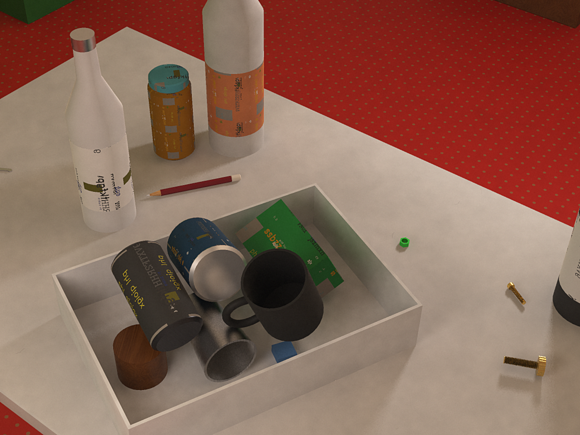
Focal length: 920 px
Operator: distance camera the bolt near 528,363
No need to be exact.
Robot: ~113 cm
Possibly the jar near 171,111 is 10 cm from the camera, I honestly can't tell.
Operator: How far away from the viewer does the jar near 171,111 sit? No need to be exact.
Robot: ~137 cm
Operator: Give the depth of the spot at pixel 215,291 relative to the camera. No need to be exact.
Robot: ~112 cm
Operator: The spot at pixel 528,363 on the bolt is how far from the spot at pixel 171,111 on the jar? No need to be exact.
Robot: ~62 cm
